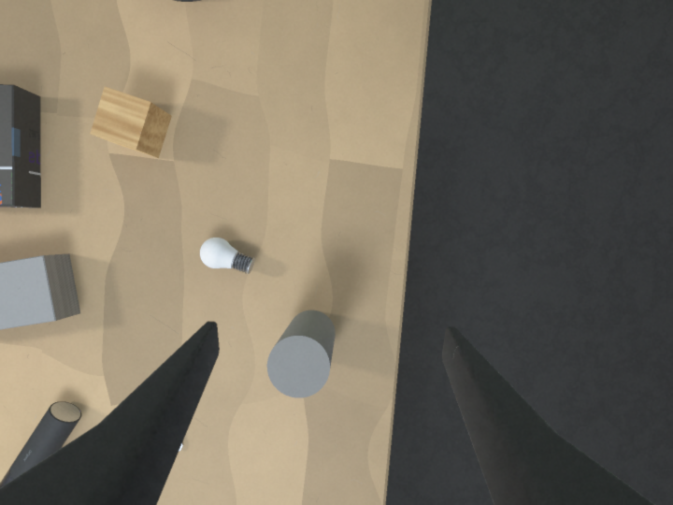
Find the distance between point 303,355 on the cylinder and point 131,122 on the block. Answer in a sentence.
As the crow flies, point 303,355 on the cylinder to point 131,122 on the block is 6.9 inches.
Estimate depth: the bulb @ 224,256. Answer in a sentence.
The distance from the camera to the bulb @ 224,256 is 10.6 inches.
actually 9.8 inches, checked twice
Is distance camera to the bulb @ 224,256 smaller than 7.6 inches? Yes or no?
No.
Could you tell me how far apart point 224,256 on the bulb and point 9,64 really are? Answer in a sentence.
From point 224,256 on the bulb to point 9,64 it is 7.3 inches.
